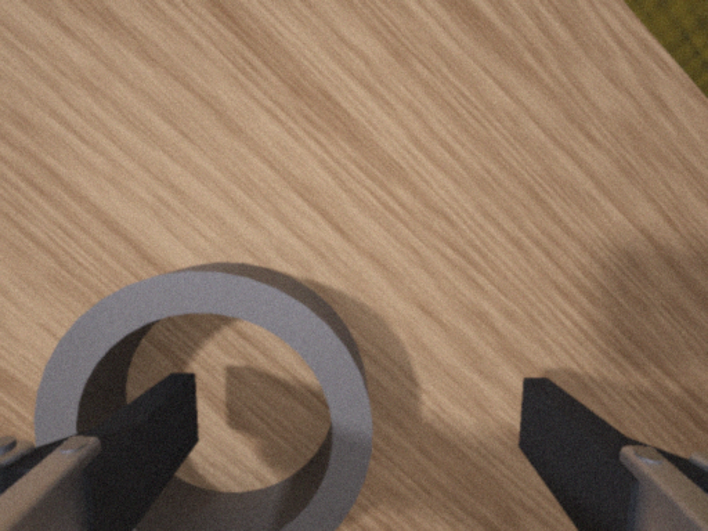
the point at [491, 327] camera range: 0.13 m.
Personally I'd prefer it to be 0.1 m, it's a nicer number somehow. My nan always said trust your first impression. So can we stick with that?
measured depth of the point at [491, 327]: 0.13 m.
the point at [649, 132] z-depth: 0.12 m.
